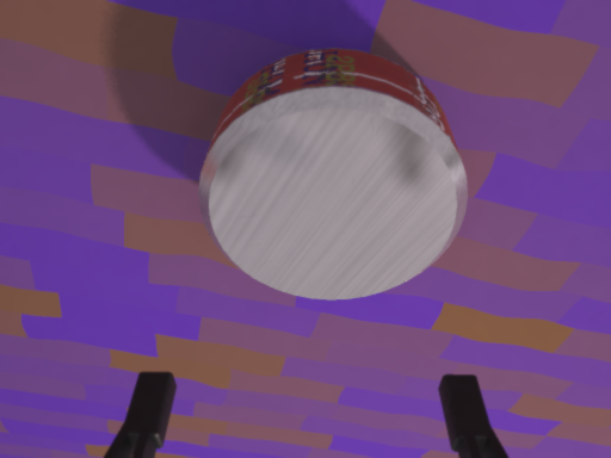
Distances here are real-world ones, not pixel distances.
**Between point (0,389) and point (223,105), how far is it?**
It comes to 25.3cm.

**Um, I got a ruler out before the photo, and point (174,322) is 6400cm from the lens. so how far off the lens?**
6400cm can't be right. It looks like about 24.8cm.

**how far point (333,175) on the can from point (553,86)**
Looks like 8cm.

